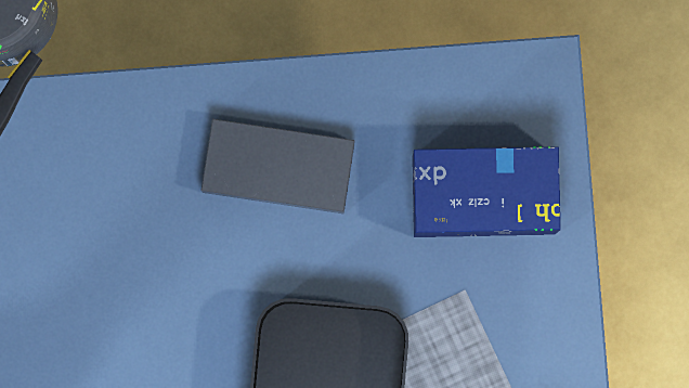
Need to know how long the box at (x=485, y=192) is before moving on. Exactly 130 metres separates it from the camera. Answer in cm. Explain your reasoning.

130 metres can't be right, so I'll go by the picture.
Distance from the camera ~ 249.8 cm
Edges: (413, 193), (559, 190)
Apparent span = sqrt((559 - 413)**2 + (193 - 190)**2) = 146 px
Focal length ~ 3160 px
Real span = distance from the camera * apparent span / focal length = 249.8 * 146 / 3160 = 11.5 cm
